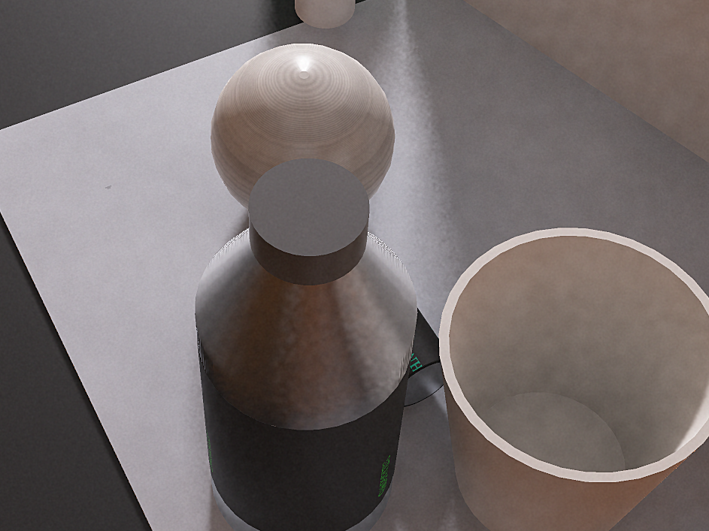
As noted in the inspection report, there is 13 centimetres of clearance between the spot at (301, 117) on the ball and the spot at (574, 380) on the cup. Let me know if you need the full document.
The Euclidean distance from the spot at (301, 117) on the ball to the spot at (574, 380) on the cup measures 13 centimetres.
